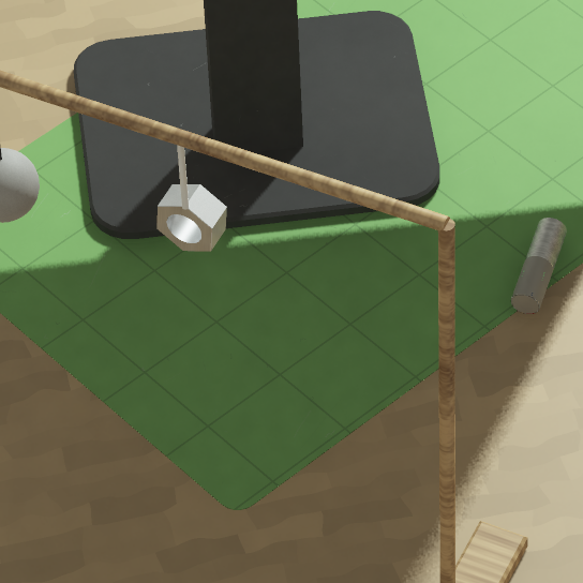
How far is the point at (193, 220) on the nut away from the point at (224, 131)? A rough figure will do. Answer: 0.4 meters
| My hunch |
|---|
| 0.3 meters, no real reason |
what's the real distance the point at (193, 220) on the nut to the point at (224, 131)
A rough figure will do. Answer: 0.4 meters
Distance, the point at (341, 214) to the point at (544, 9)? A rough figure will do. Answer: 0.2 meters
